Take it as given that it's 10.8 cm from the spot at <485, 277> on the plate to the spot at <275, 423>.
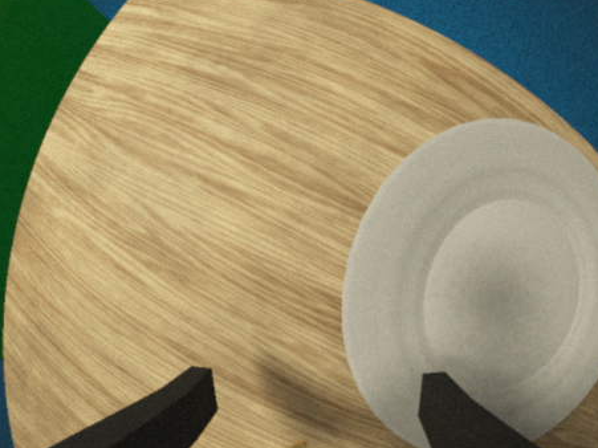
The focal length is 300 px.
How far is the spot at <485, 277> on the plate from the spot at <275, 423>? 10.8 cm
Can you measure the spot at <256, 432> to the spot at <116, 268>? 9.8 cm
